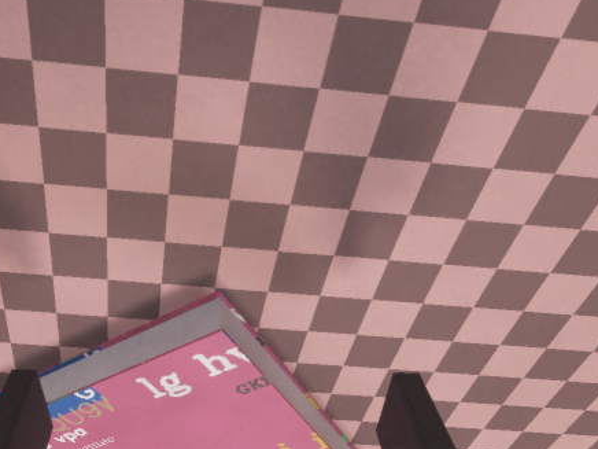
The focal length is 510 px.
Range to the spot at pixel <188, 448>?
The spot at pixel <188, 448> sits about 18.1 cm away.

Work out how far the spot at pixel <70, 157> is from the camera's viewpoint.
Roughly 12.2 cm from the viewpoint.

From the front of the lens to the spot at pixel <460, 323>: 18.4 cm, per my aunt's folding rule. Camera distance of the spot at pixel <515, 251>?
The camera is 16.7 cm from the spot at pixel <515, 251>.

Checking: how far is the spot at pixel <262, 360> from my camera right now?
That's 17.1 cm.

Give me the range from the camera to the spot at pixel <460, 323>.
Using the given value, 18.4 cm.

